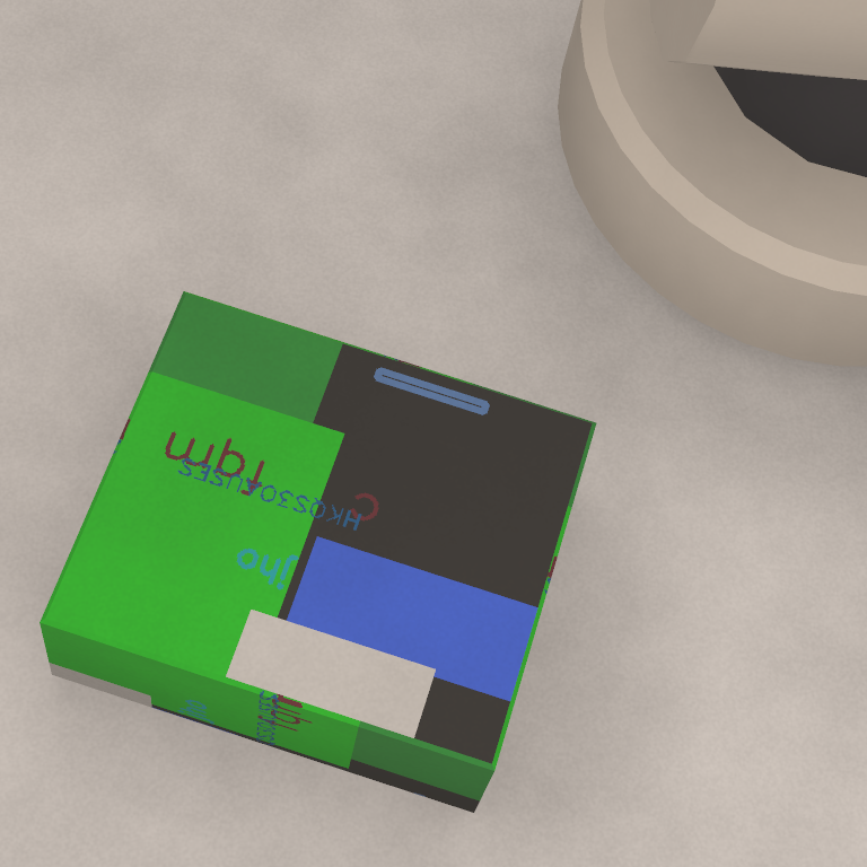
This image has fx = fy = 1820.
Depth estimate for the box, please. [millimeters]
314
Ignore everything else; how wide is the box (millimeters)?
79
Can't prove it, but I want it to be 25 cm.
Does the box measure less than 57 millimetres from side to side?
no
